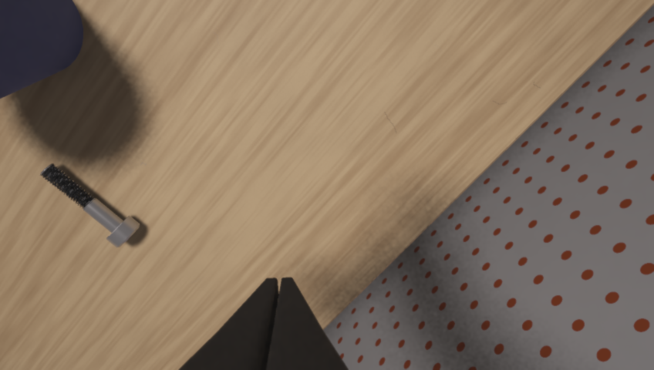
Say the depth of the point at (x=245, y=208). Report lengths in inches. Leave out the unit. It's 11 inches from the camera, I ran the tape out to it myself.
11
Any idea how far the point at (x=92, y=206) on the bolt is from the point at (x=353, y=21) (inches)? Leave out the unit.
7.2
